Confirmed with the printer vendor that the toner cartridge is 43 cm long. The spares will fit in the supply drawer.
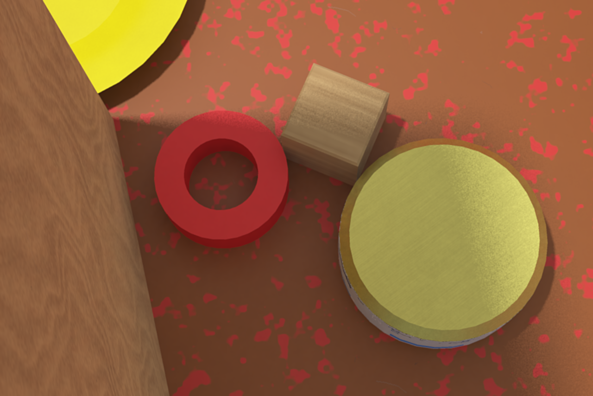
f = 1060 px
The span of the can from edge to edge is 8 cm.
